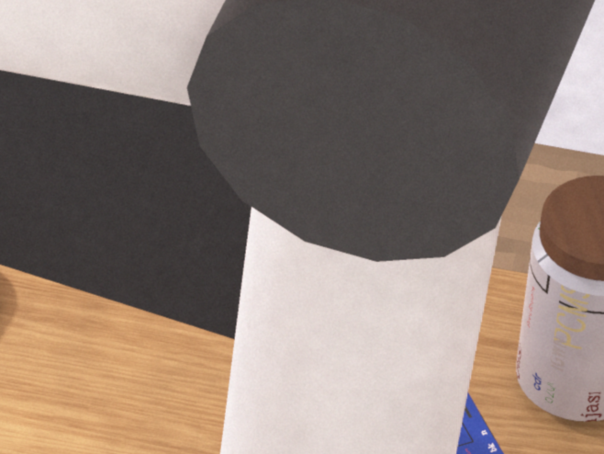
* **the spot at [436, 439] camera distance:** 120 cm
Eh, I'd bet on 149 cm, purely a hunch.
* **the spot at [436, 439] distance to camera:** 120 cm
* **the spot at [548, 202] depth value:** 185 cm
